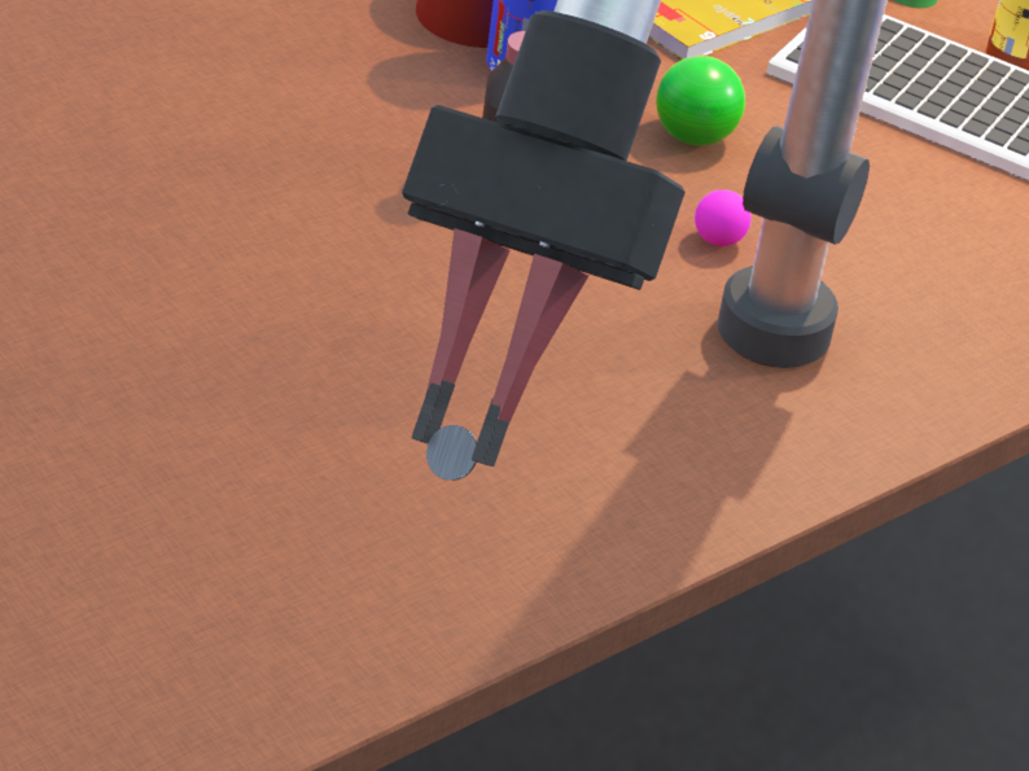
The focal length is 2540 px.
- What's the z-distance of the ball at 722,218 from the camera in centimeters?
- About 177.8 cm
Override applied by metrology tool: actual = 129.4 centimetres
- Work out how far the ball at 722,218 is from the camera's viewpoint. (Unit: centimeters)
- 129.4 cm
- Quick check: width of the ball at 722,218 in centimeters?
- About 2.8 cm
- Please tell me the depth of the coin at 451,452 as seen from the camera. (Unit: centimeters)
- About 84.6 cm
